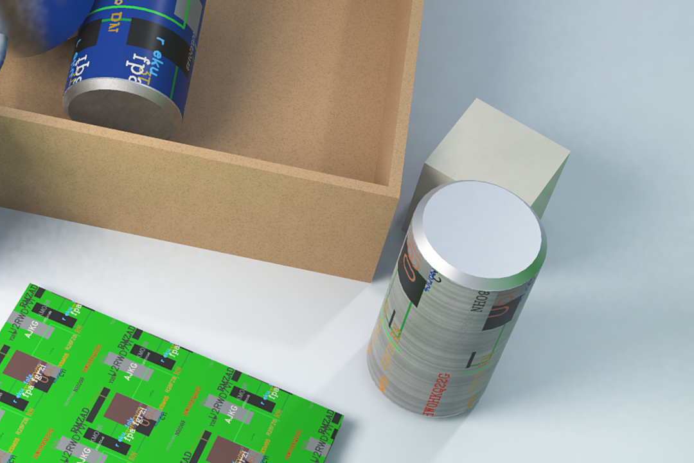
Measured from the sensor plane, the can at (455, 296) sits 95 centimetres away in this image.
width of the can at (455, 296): 7.2 centimetres
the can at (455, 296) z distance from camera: 95 centimetres
